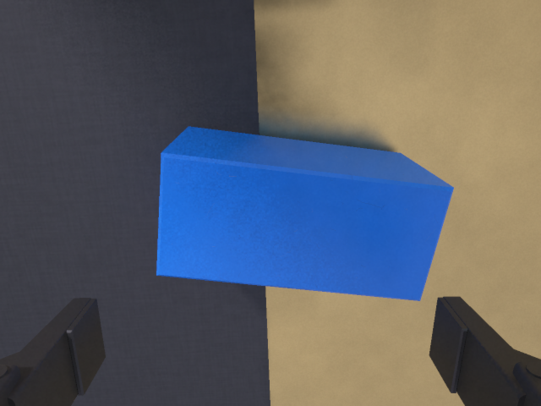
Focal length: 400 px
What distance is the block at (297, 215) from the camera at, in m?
0.13

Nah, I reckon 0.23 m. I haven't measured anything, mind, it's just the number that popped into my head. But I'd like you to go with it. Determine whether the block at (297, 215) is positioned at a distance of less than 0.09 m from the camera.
No

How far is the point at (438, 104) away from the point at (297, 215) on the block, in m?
0.09

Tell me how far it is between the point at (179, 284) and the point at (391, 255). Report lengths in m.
0.11

